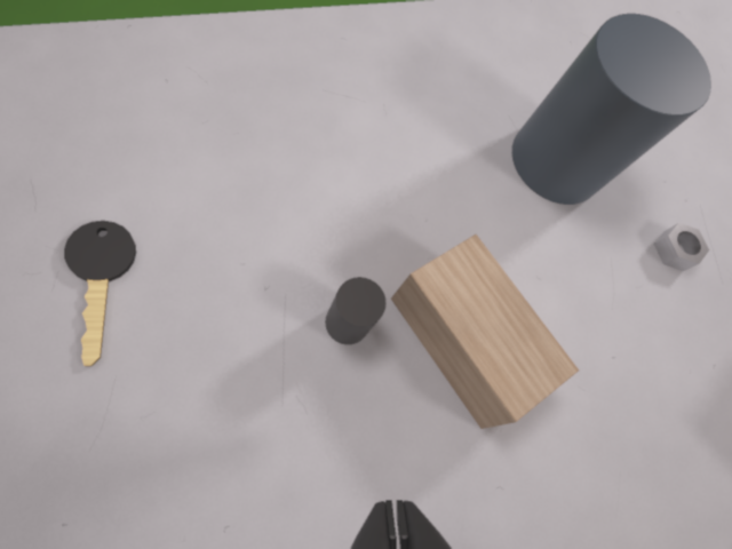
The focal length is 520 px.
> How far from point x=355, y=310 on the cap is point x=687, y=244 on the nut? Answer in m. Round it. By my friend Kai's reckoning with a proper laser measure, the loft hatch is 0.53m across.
~0.18m
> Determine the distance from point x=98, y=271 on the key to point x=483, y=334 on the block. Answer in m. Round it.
Roughly 0.15m.
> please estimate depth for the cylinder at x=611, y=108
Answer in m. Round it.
Close to 0.2m.
